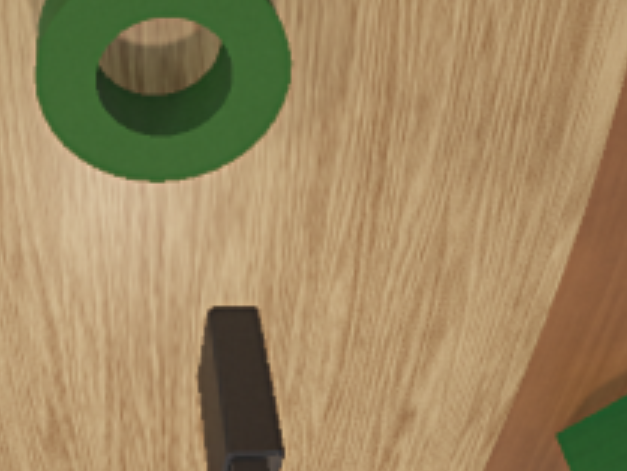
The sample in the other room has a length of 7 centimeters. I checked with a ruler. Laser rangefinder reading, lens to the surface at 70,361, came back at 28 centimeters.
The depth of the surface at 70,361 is 28 centimeters.
